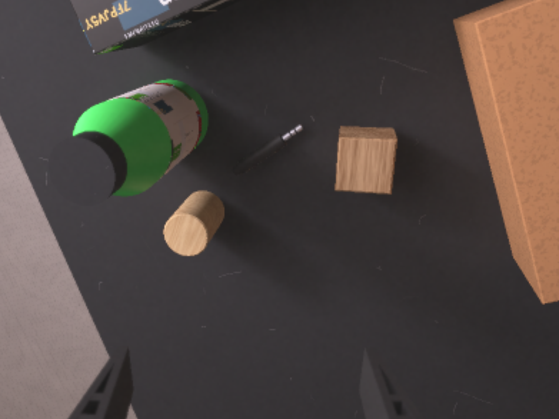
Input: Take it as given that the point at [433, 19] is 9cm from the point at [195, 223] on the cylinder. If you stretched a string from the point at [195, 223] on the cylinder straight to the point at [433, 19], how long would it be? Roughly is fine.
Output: 9cm
